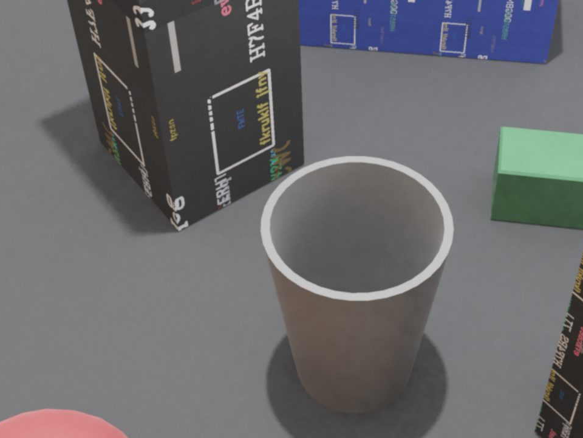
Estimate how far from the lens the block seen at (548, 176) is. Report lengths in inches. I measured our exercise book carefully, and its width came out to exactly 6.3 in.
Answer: About 17.2 in from the camera.
